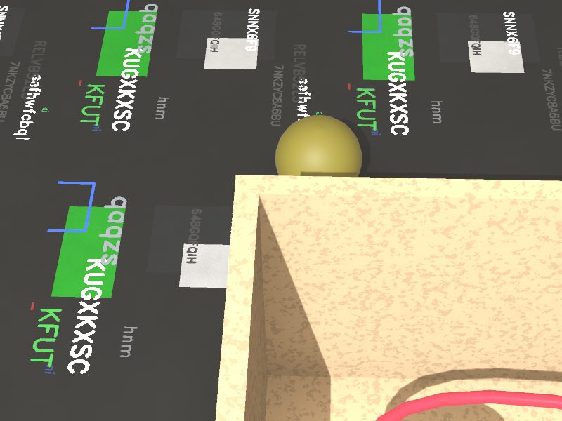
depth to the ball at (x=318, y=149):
68.5 cm
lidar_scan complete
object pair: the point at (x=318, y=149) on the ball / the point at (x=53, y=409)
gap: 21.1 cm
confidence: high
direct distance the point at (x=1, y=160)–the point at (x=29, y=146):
2 cm
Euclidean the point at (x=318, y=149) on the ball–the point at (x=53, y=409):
21.1 cm
